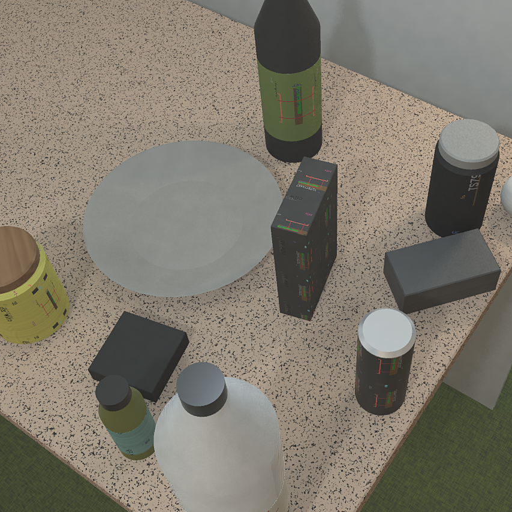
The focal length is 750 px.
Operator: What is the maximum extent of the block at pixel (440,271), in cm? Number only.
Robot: 12
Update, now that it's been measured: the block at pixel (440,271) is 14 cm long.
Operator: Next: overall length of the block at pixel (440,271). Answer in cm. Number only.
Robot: 14
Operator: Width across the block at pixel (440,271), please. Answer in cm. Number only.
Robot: 8.4
